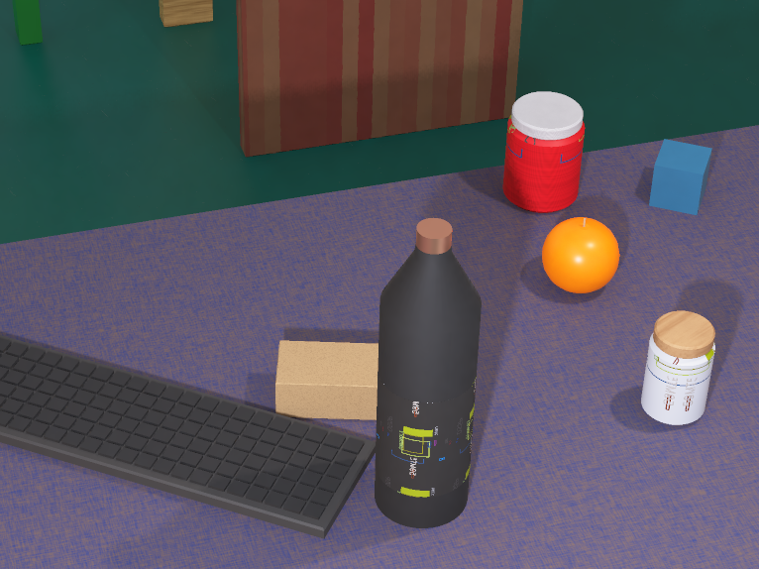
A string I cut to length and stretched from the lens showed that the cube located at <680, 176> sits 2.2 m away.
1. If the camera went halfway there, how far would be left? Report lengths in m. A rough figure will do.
1.1 m
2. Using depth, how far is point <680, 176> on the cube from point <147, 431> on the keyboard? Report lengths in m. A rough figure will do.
approximately 0.7 m
